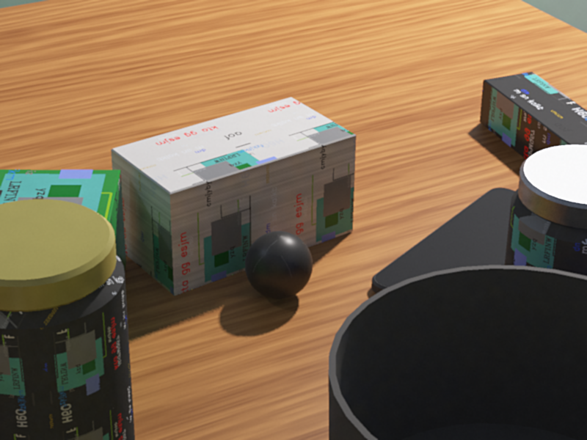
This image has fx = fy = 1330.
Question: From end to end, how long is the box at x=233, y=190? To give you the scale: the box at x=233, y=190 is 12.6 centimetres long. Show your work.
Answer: Physical size = 12.6 cm, as given
No estimate is needed, so the answer is 12.6 cm.
